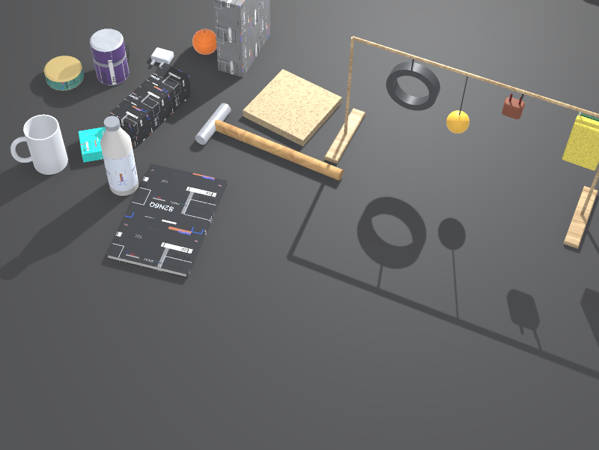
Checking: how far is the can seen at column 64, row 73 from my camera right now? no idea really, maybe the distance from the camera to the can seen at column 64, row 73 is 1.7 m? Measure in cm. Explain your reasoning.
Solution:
Real size ≈ 8.3 cm
Edge pixels: (45, 76), (81, 69)
Apparent size = √((81 - 45)² + (76 - 69)²) = 37 px
Focal length ≈ 980 px
Depth = focal length · real size / apparent size = 980 · 8.3 / 37 = 219.8 cm
